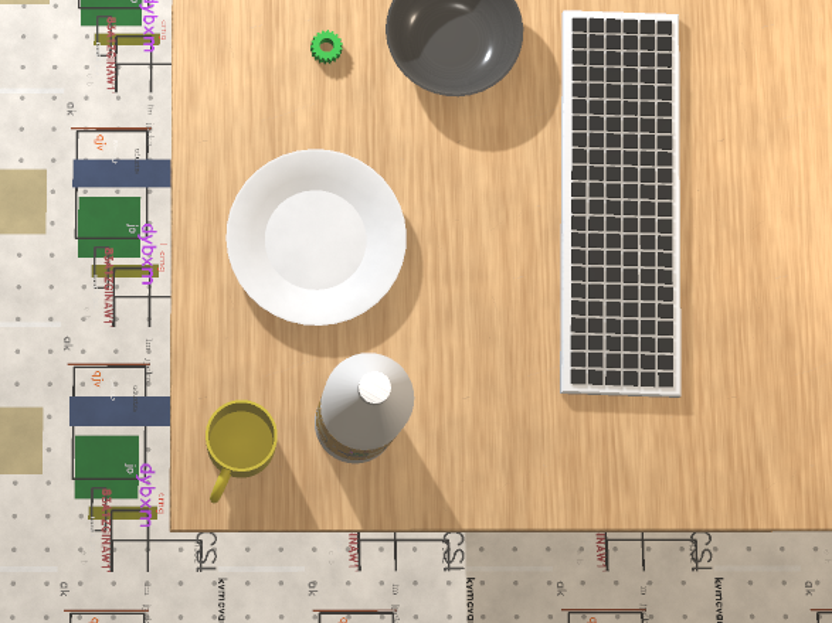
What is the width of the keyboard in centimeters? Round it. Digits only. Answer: 13
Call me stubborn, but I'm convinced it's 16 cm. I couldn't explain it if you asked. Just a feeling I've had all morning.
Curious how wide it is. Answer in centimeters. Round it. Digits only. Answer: 13
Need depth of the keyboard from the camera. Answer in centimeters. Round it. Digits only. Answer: 217
